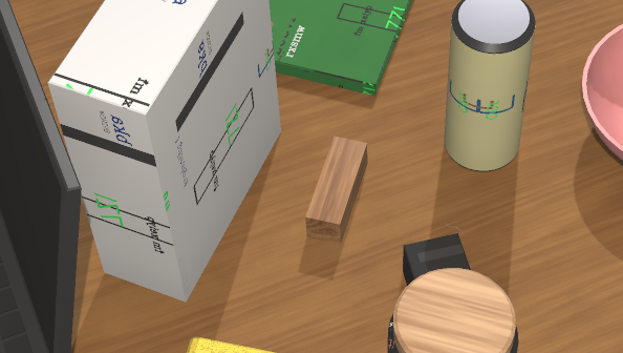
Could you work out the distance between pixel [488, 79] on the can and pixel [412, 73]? I'd say 14.6 centimeters.
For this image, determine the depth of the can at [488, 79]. That's 90.9 centimeters.
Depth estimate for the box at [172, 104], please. Depth: 81.2 centimeters.
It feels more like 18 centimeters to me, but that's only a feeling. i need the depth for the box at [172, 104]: Close to 81.2 centimeters.
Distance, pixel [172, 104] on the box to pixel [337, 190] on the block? Around 18.4 centimeters.
